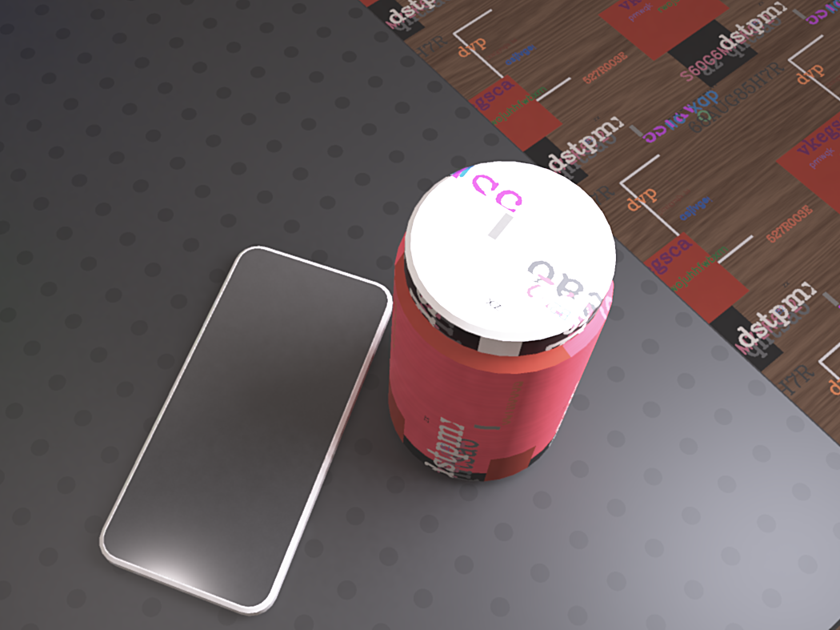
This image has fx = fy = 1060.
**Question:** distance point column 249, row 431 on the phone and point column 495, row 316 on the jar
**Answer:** ~15.5 centimeters

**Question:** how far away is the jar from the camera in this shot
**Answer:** ~33.7 centimeters

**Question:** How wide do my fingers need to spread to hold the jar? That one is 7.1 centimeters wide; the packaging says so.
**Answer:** 7.1 centimeters

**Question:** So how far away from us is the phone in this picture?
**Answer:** ~45.4 centimeters

